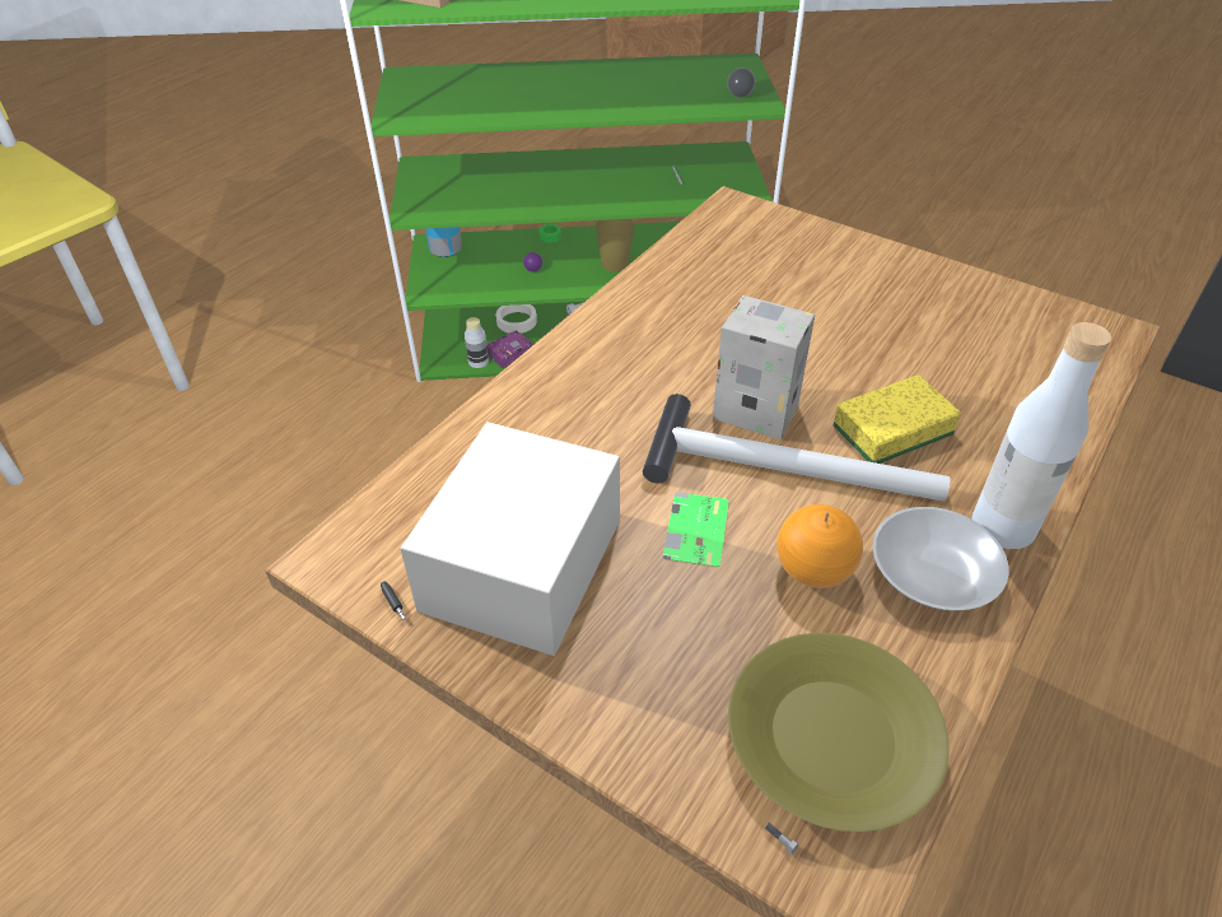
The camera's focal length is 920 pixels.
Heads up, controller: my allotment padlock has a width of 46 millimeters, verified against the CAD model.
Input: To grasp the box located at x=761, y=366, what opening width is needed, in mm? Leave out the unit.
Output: 87
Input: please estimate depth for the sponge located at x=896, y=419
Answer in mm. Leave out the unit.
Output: 951
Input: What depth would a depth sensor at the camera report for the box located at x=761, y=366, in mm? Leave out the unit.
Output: 922
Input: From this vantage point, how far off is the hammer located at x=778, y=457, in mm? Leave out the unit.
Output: 927
